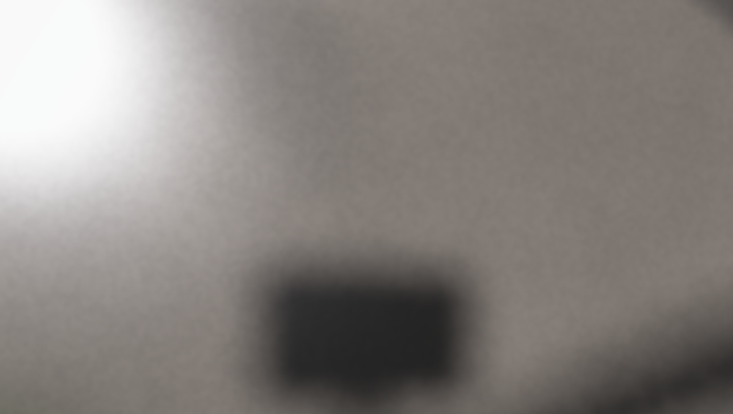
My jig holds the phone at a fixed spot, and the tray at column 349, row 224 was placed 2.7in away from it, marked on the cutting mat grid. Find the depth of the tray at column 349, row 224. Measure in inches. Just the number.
2.7
